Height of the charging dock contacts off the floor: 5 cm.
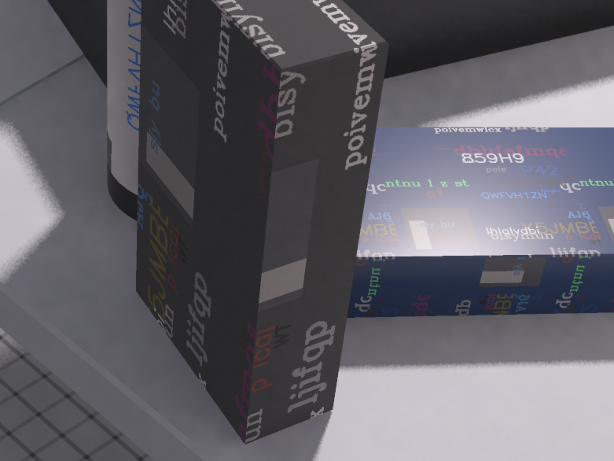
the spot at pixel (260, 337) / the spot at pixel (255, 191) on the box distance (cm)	6
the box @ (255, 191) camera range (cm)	47
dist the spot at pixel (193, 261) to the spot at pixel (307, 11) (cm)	12
